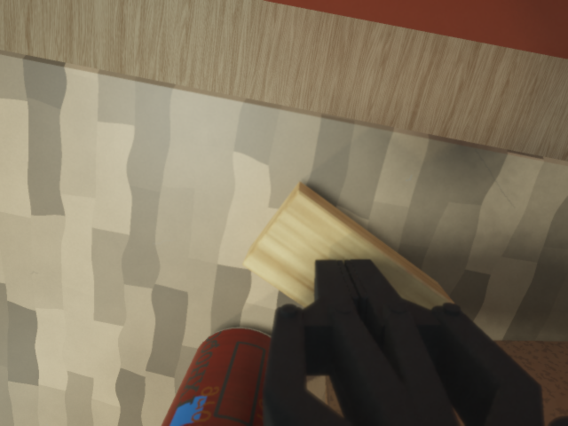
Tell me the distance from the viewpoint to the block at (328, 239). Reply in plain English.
Estimated at 0.129 metres.
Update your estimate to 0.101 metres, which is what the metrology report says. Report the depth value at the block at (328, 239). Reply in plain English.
The depth is 0.101 metres.
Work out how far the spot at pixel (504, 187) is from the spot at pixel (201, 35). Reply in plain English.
0.806 metres
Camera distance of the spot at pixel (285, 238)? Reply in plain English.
0.102 metres.
